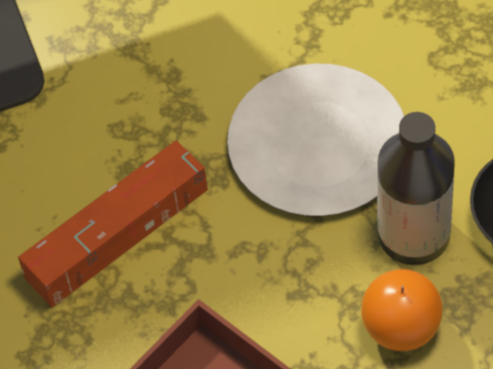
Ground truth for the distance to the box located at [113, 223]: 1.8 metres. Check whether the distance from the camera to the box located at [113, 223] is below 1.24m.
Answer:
no
